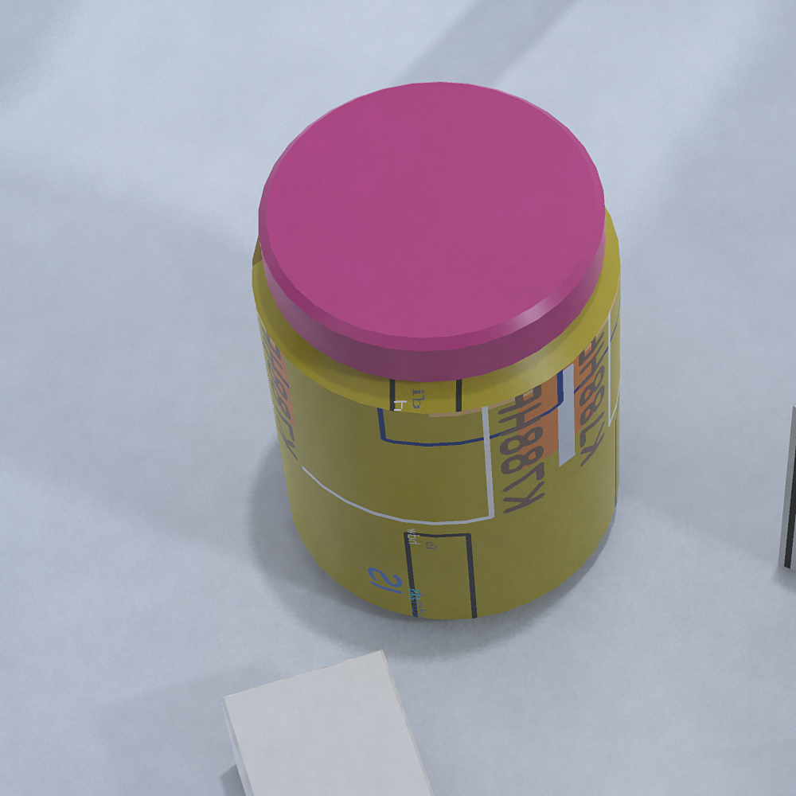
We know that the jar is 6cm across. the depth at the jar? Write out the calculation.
Real size ≈ 6.0 cm, as given
Opposite edges: (268, 380), (619, 320)
Size in pixels = √((619 − 268)² + (380 − 320)²) = 356 px
Focal length ≈ 2730 px
Depth = focal length × real size ÷ size in pixels = 2730 × 6.0 ÷ 356 = 46.0 cm
